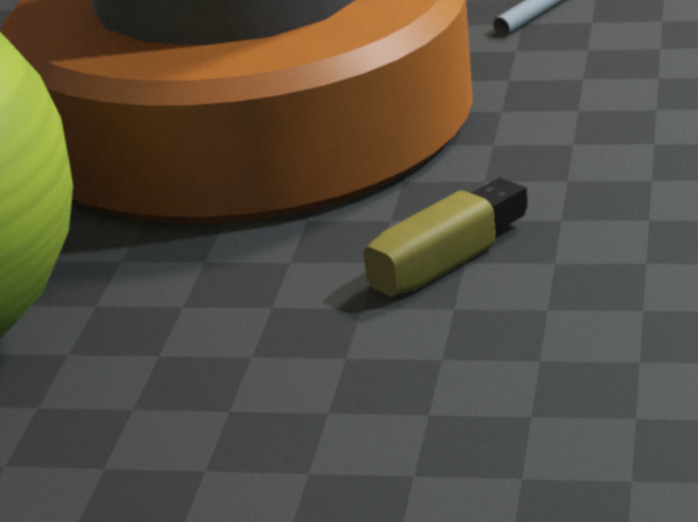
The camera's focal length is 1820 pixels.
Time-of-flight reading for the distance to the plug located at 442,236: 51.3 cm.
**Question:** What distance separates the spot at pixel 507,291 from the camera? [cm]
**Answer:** 51

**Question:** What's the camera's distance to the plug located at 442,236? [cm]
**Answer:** 51.3

